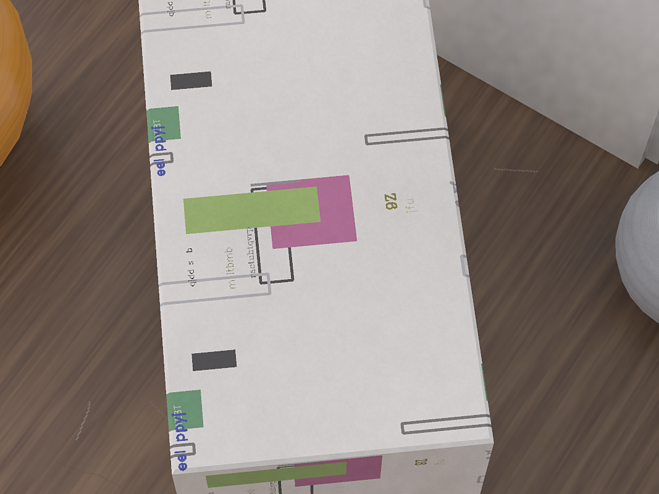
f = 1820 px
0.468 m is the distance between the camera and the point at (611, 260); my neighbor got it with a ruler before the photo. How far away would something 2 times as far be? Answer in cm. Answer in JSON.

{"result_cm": 93.6}

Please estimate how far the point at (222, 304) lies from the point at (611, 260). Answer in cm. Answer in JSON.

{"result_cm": 12.7}

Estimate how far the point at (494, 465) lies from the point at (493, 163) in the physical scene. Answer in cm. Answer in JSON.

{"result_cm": 8.3}

